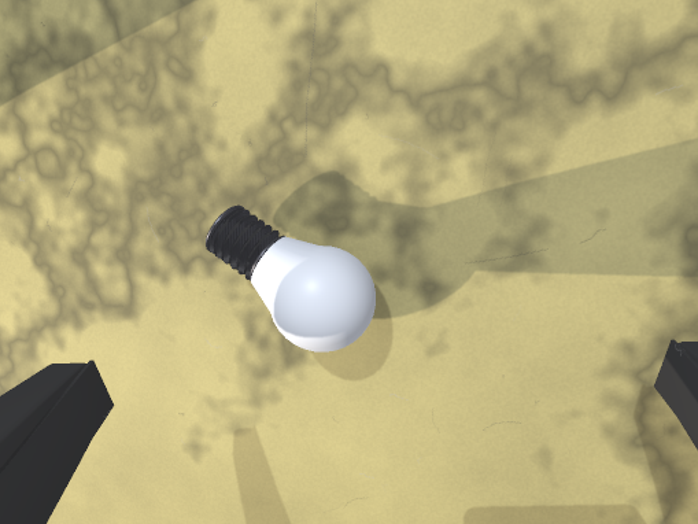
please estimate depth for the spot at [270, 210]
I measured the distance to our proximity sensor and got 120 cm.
The depth is 12.3 cm.
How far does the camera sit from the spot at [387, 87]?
11.1 cm, roughly.
